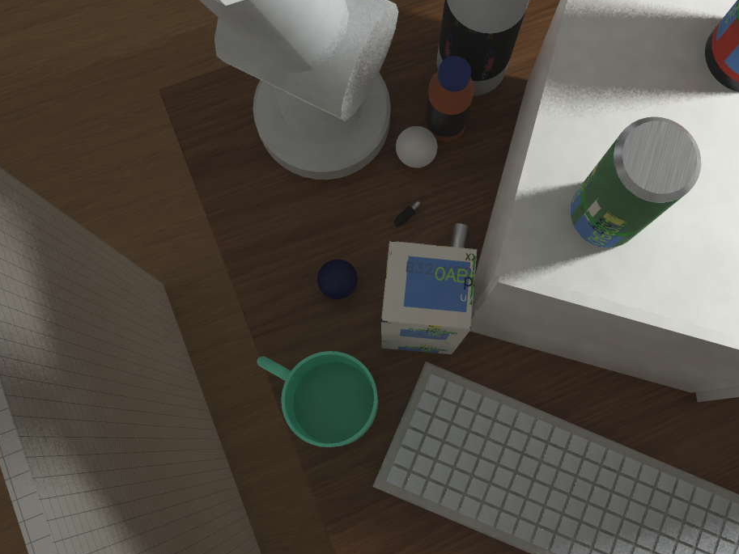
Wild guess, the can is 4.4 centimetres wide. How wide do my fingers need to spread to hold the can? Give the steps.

Distance ~ 53.6 cm
Opposite edges: (604, 154), (663, 212)
Size in the image = sqrt((663 - 604)**2 + (212 - 154)**2) = 83 px
Focal length ~ 890 px
True size = distance * size in the image / focal length = 53.6 * 83 / 890 = 5.0 cm
